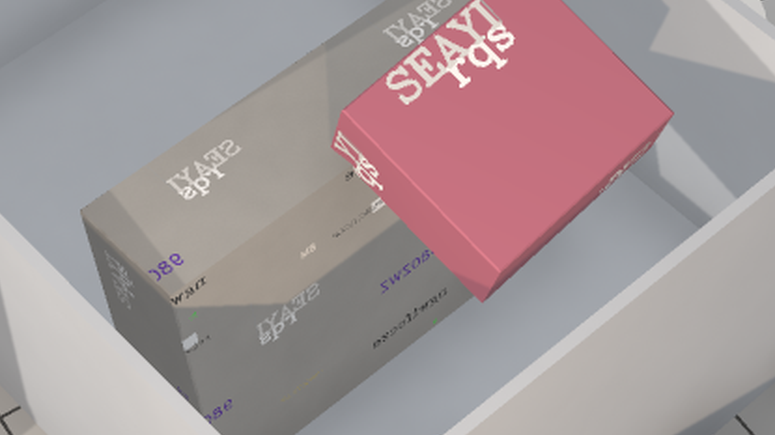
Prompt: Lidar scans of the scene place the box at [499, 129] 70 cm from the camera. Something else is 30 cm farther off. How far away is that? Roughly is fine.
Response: 100 cm

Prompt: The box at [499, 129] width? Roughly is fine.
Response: 8 cm

